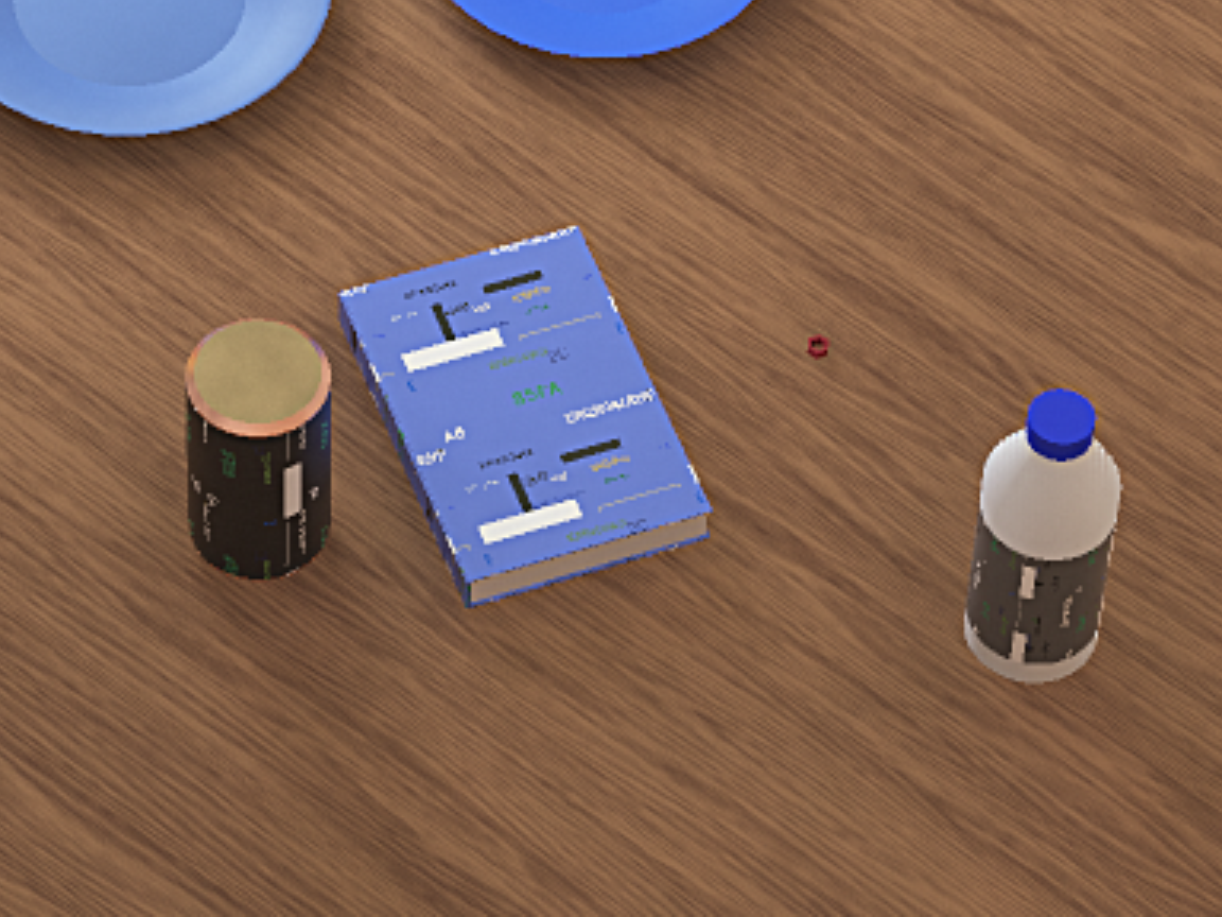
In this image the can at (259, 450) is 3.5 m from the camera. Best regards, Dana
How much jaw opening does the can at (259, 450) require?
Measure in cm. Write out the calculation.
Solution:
Distance ≈ 350.0 cm, as given
Edges: (189, 448), (329, 448)
Size in pixels = 329 - 189 = 140 px
Focal length ≈ 6760 px
Physical size = distance * size in pixels / focal length = 350.0 * 140 / 6760 = 7.2 cm
